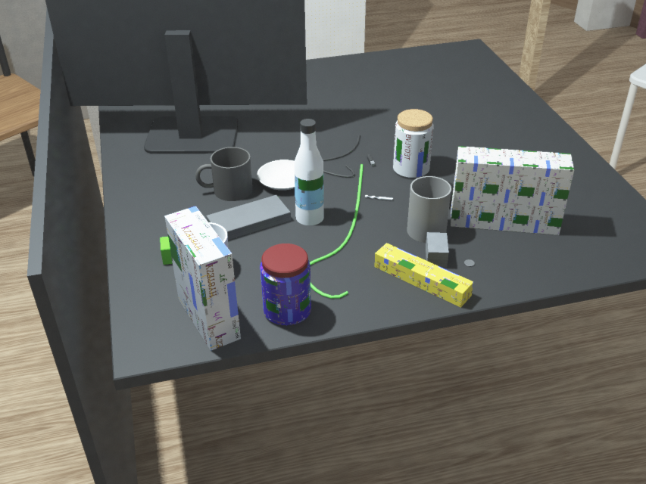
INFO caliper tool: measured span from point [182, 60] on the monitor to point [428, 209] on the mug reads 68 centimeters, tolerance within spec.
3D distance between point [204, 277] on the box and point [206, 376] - 115 centimeters
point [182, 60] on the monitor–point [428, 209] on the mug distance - 68 centimeters
